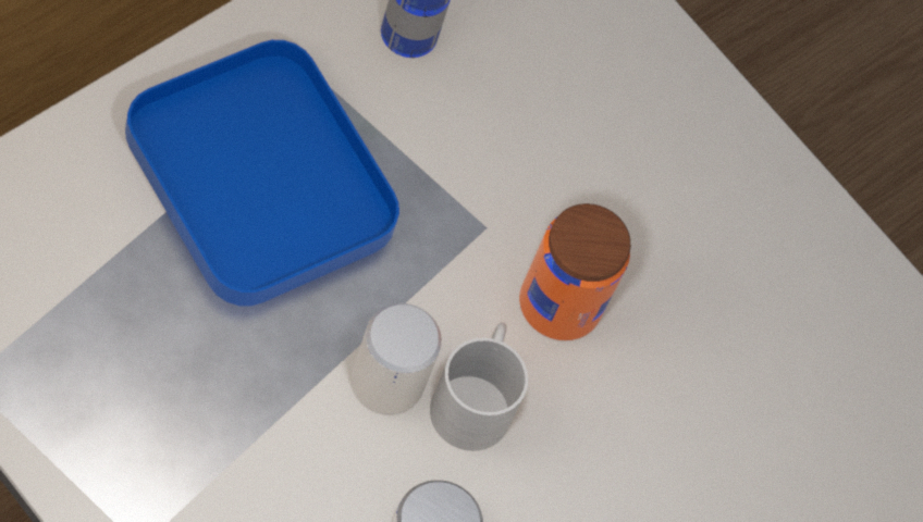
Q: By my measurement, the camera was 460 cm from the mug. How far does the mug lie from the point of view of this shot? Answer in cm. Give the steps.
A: Depth = 460.0 cm, as given
So the depth is 460.0 cm.
